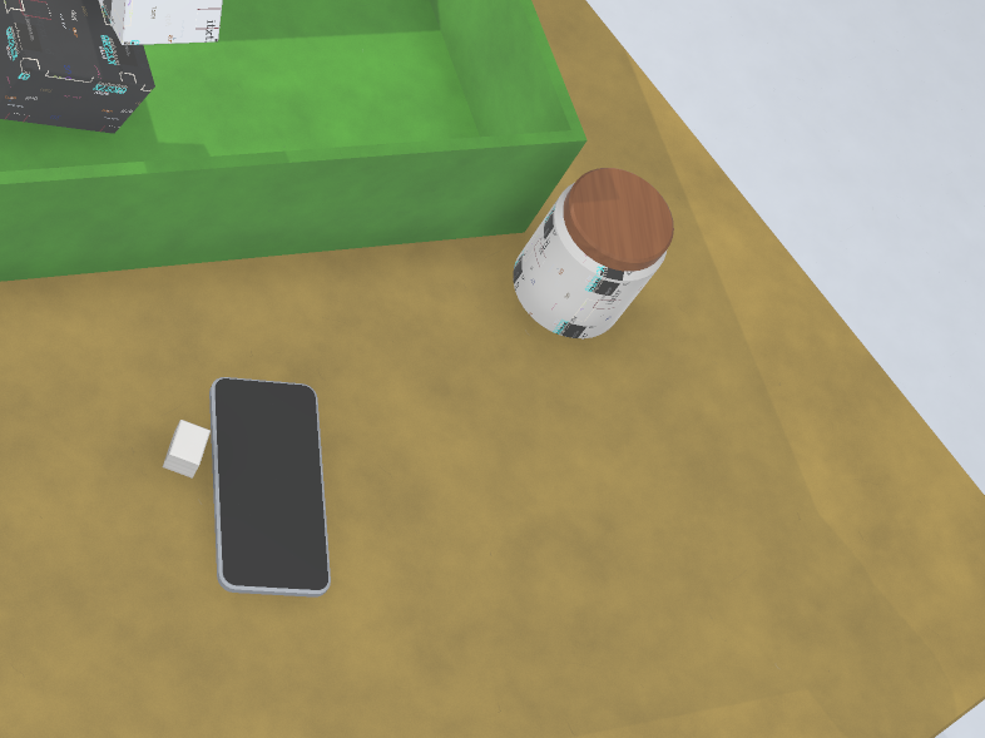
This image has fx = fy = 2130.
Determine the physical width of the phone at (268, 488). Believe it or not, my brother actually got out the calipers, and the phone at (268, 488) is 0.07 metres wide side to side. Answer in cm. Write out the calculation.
Actual size = 7.0 cm (given)
So the width is 7.0 cm.
